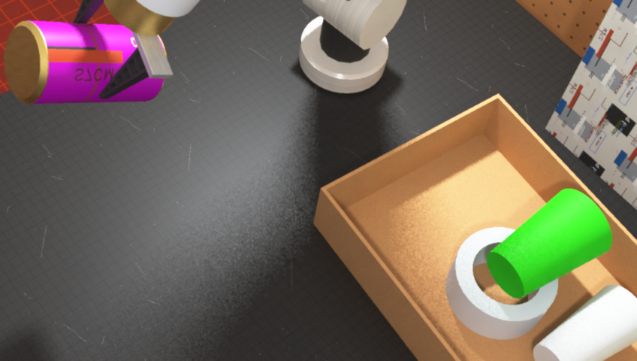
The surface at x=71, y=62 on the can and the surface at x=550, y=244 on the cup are 51 cm apart.
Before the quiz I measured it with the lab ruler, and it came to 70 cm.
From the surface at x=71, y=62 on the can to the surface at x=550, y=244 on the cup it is 70 cm.
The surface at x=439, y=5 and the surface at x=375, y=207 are 48 cm apart.
